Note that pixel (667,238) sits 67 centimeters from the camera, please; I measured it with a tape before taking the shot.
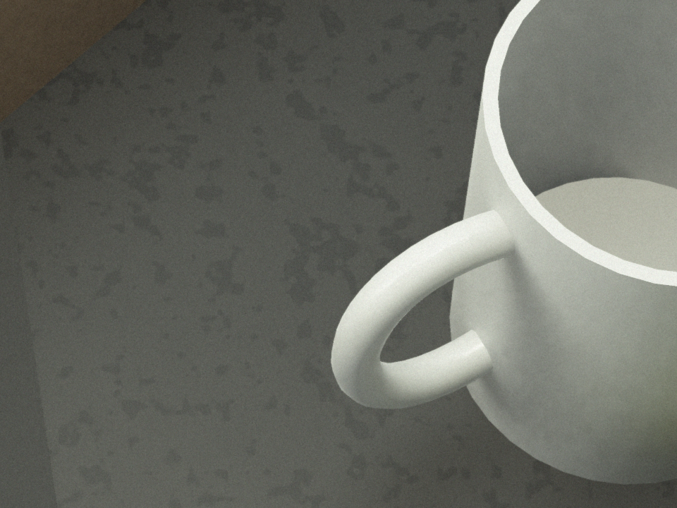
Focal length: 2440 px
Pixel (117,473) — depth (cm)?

about 63.9 centimeters

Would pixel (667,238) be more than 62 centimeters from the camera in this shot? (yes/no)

yes

